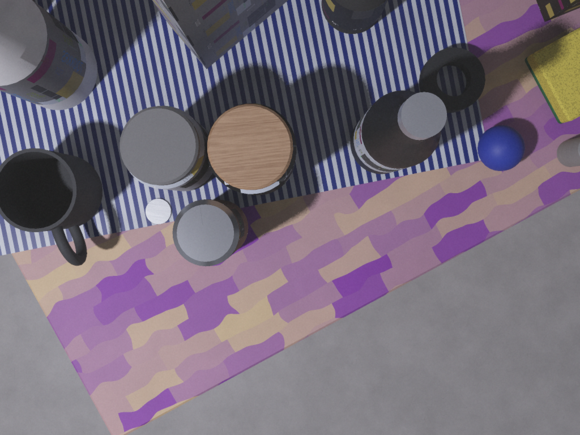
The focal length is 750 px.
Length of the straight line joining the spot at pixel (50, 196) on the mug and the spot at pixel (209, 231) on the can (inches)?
8.4 in

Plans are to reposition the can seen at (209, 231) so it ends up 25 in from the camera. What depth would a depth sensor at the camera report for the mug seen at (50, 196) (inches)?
28.4 in

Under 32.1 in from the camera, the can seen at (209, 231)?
Yes

